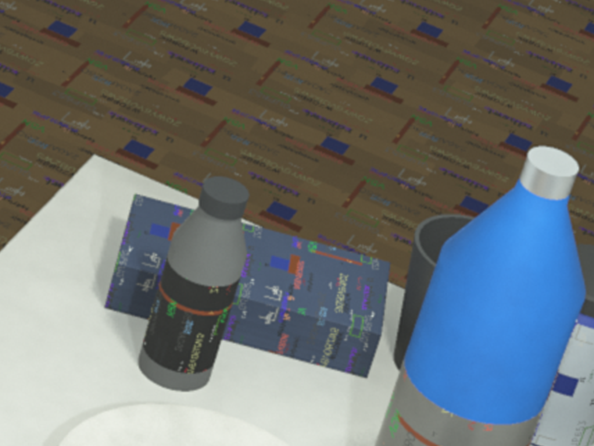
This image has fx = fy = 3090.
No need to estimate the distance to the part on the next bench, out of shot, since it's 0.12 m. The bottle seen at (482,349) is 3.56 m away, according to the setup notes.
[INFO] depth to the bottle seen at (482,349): 3.56 m
